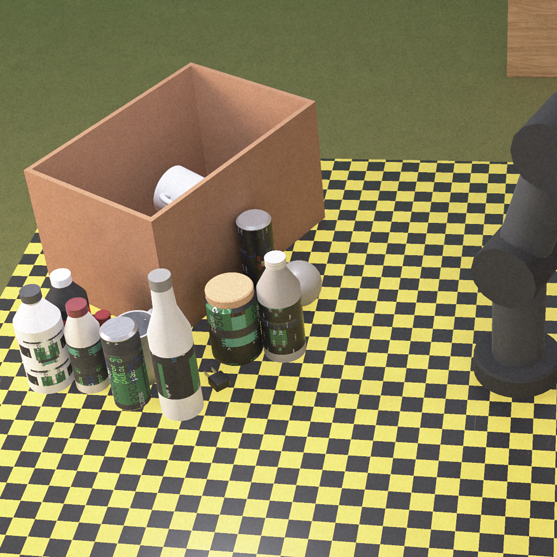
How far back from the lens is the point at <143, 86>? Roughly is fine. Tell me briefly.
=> Close to 4 m.
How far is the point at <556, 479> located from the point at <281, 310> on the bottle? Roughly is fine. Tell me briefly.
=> roughly 0.4 m
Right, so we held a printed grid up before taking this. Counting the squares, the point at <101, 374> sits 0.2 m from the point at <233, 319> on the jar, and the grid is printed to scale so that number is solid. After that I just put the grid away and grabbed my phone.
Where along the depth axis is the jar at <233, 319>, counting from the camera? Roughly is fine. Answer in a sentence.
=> The camera is 1.8 m from the jar at <233, 319>.
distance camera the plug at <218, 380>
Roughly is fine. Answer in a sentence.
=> The depth is 1.8 m.
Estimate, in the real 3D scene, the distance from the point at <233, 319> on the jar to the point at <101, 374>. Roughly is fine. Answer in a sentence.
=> No need to estimate: it's 0.2 m.
